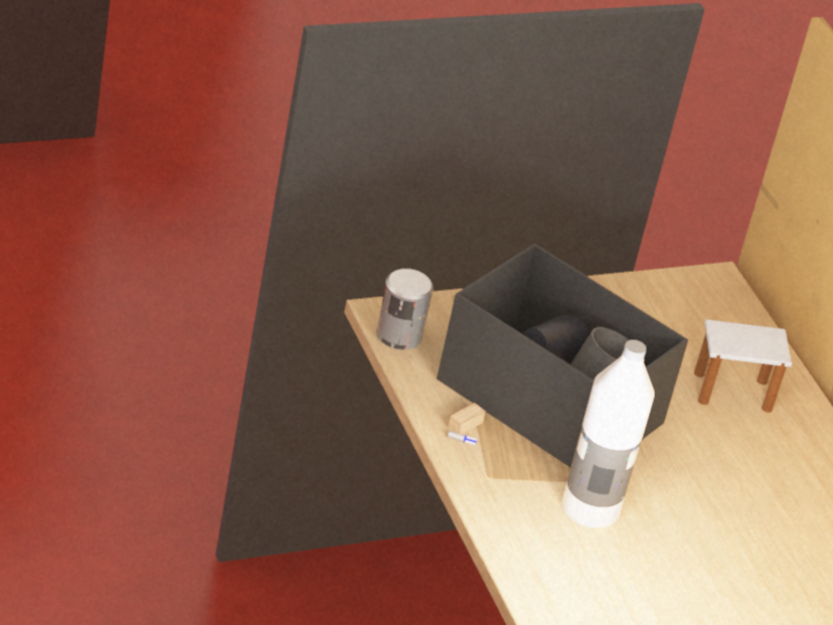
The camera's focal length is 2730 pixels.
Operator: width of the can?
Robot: 0.07 metres
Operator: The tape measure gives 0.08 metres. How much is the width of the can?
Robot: 0.08 metres
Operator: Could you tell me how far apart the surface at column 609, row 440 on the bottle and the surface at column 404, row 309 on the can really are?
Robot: 0.52 metres
